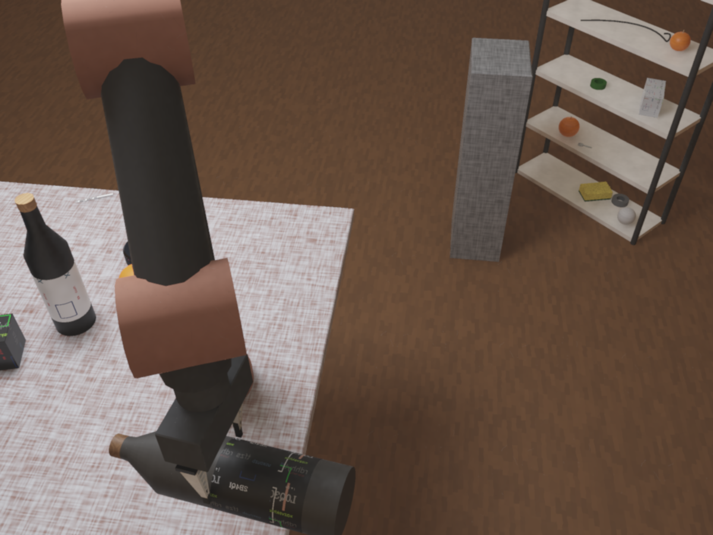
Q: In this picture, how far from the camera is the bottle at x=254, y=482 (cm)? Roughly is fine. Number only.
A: 83
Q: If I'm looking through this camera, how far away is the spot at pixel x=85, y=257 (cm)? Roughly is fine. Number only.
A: 150
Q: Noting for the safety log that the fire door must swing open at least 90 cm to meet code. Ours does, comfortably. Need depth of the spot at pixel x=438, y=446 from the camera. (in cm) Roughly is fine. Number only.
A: 204
